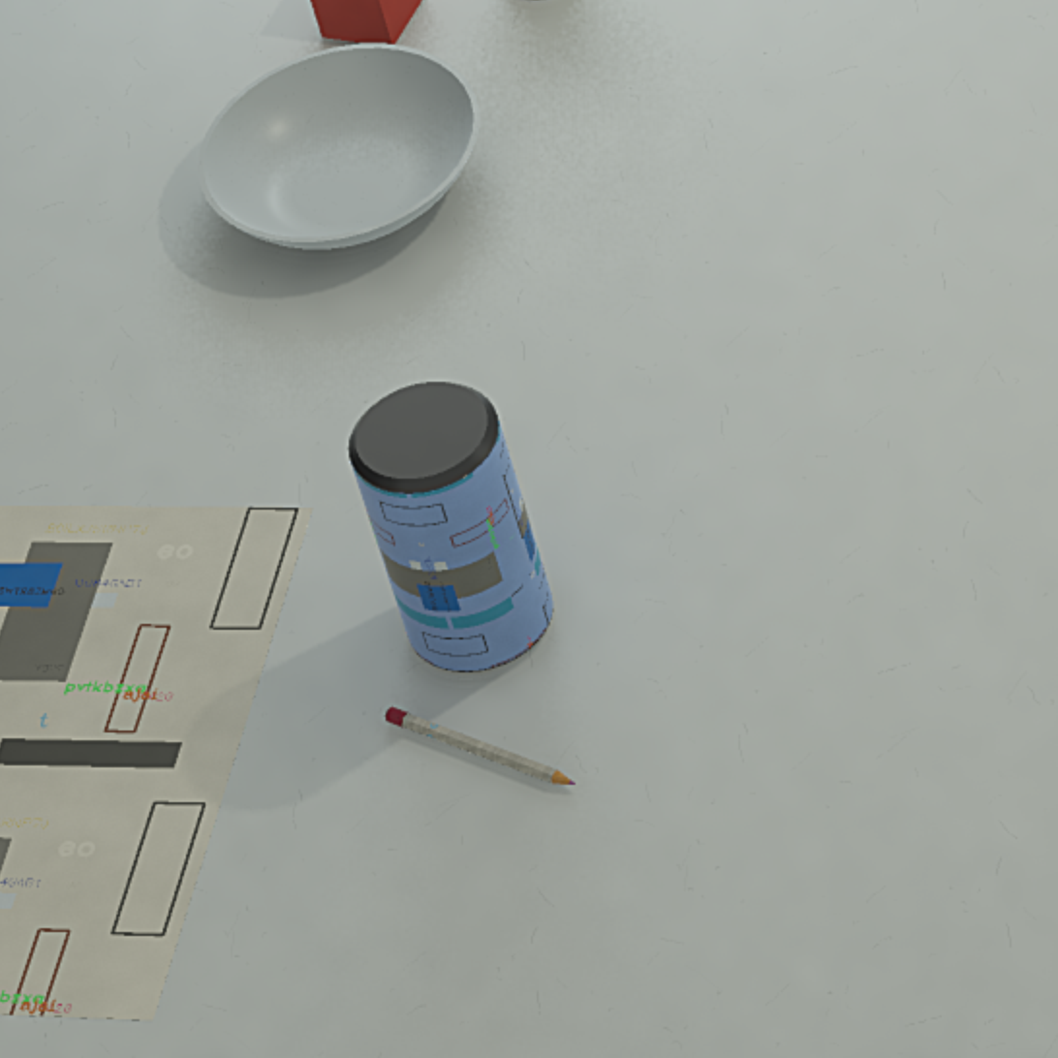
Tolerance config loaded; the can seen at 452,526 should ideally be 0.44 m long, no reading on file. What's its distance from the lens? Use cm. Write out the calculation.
Physical size ~ 13.2 cm
Edge pixels: (406, 386), (498, 664)
Size in pixels = sqrt((498 - 406)**2 + (664 - 386)**2) = 293 px
Focal length ~ 5880 px
Depth = focal length * physical size / size in pixels = 5880 * 13.2 / 293 = 264.9 cm
